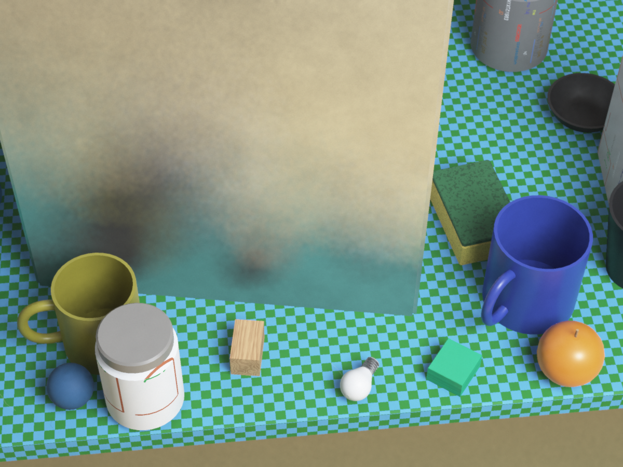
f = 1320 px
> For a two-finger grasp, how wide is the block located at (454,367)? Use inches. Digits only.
1.5
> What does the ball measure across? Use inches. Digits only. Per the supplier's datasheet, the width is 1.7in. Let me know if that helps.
1.7
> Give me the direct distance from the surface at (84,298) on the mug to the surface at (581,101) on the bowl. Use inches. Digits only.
24
